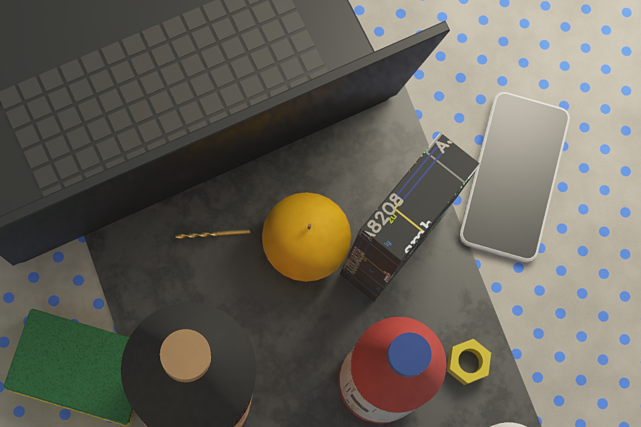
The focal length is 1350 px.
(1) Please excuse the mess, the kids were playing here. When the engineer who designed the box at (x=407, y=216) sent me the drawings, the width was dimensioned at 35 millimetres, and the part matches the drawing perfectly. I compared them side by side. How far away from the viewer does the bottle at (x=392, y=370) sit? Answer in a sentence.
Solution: That's 840 millimetres.
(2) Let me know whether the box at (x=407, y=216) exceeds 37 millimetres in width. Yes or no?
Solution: no
